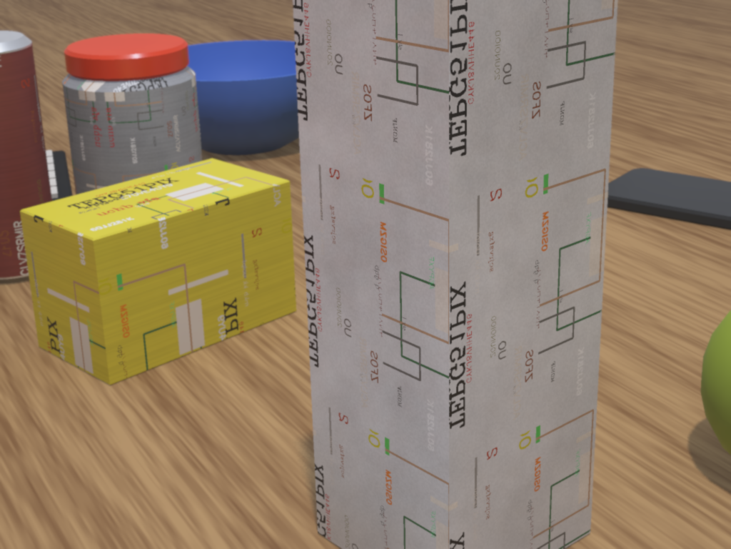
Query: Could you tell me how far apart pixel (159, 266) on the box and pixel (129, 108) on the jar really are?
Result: 16.4 centimeters
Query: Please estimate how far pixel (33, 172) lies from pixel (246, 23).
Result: 83.9 centimeters
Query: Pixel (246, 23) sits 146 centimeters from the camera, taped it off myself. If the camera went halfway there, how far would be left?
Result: 73 centimeters
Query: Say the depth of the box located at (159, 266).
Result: 55.3 centimeters
